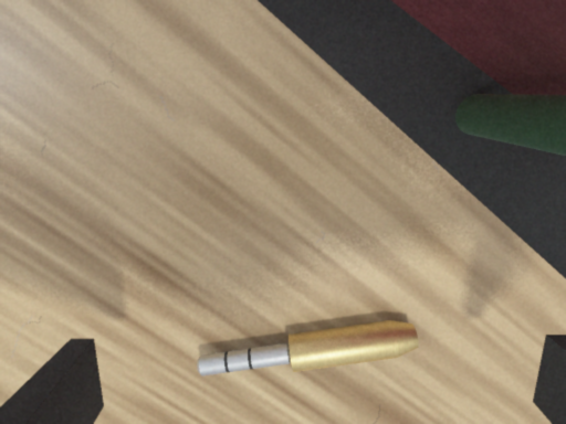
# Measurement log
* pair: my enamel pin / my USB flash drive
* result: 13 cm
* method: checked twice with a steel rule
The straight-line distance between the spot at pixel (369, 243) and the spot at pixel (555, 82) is 76 cm.
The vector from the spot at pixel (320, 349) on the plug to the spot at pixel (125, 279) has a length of 6 cm.
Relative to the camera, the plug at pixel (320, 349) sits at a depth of 12 cm.
